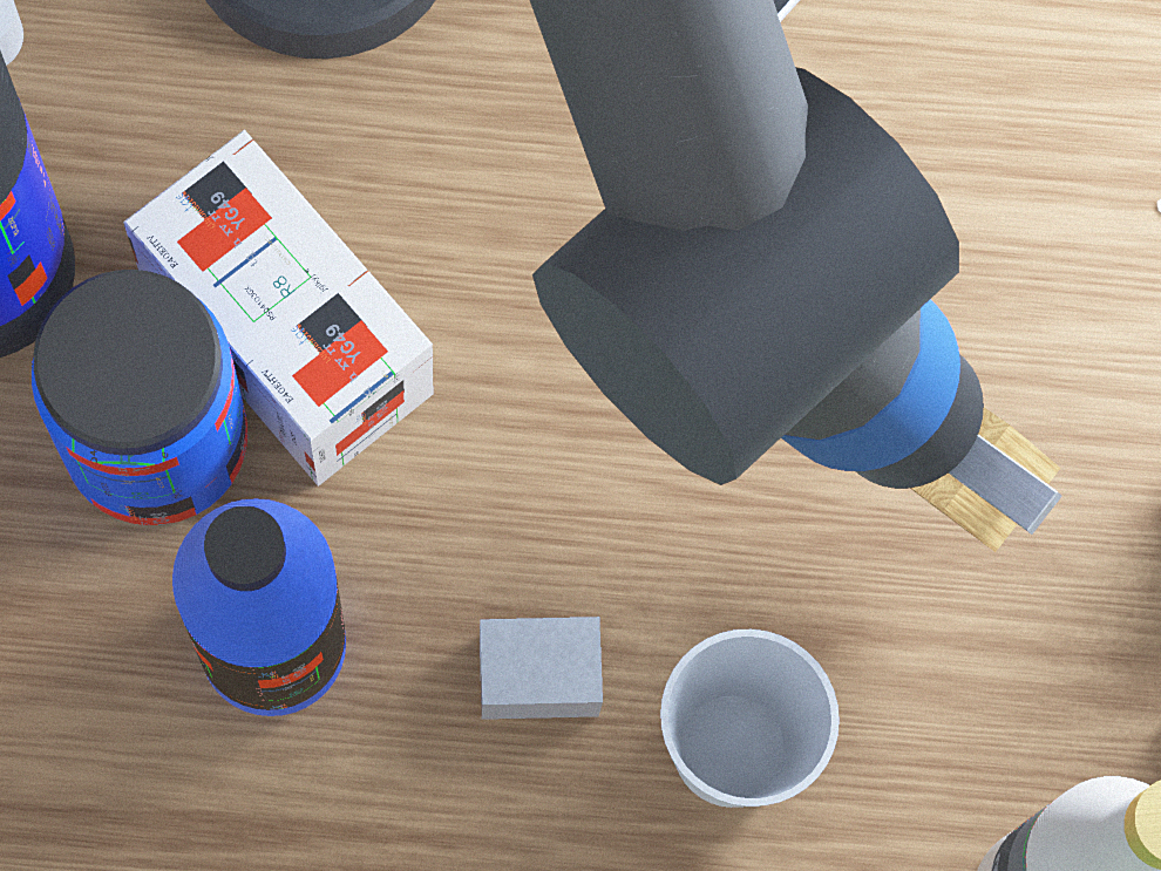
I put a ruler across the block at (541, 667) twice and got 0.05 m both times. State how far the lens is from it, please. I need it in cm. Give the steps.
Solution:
Real size = 5.0 cm (from the question)
Edge pixels: (481, 669), (601, 666)
Size in pixels = sqrt((601 - 481)^2 + (669 - 666)^2) = 120 px
Focal length ≈ 2830 px
Depth = focal length * real size / size in pixels = 2830 * 5.0 / 120 = 117.9 cm
